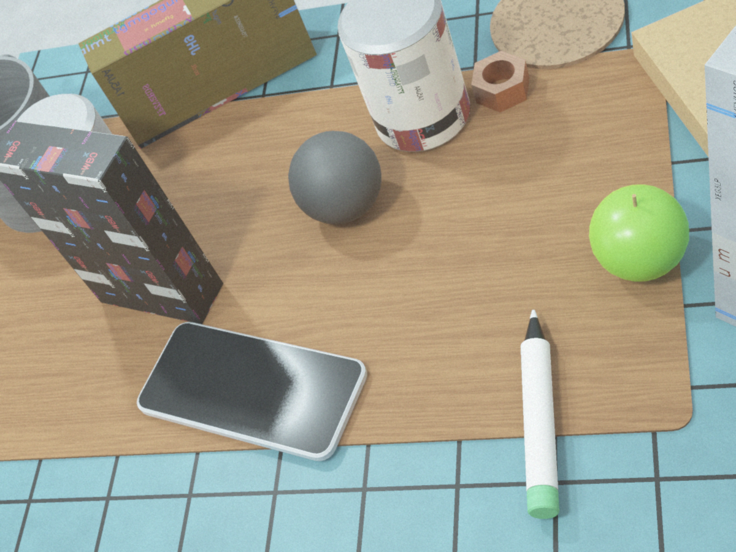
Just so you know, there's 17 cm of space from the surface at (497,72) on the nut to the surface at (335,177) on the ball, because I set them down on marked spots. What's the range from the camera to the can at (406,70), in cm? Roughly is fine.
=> 77
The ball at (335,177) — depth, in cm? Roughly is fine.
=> 77
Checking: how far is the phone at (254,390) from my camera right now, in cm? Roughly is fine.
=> 75
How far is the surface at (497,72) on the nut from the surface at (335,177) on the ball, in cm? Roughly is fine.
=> 17
